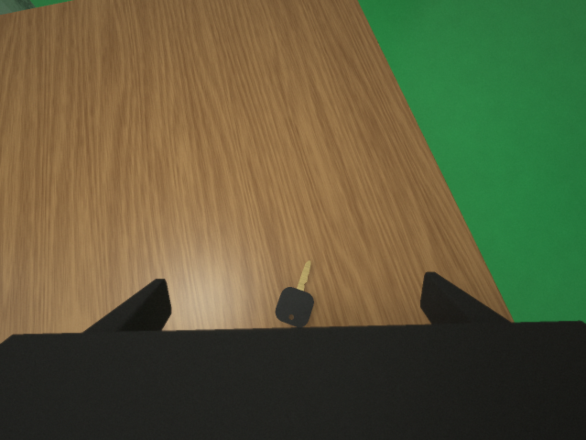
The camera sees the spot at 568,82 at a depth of 1.22 metres.
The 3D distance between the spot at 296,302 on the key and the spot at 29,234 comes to 0.24 metres.
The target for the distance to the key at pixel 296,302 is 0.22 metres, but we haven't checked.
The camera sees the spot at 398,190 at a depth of 0.26 metres.
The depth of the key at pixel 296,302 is 0.23 metres.
